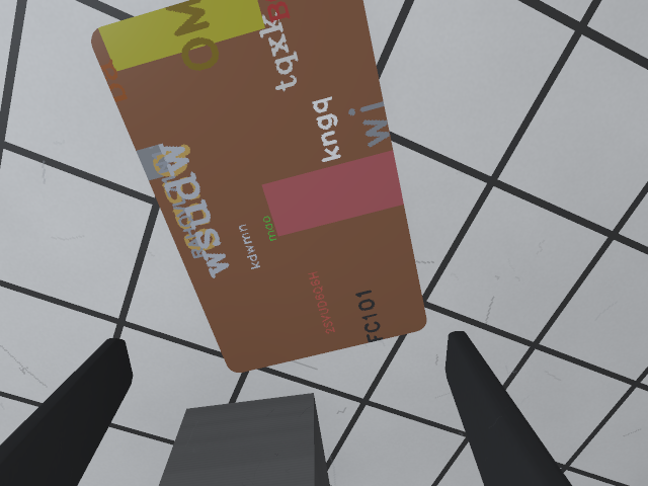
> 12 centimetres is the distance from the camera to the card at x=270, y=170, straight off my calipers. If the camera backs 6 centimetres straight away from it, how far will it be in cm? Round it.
That comes to 18 centimetres.
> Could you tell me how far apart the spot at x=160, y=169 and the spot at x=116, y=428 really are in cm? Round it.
10 centimetres
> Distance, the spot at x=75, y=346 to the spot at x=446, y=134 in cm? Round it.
13 centimetres
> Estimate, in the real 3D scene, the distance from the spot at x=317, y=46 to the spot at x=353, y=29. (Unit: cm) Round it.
I get 1 centimetre.
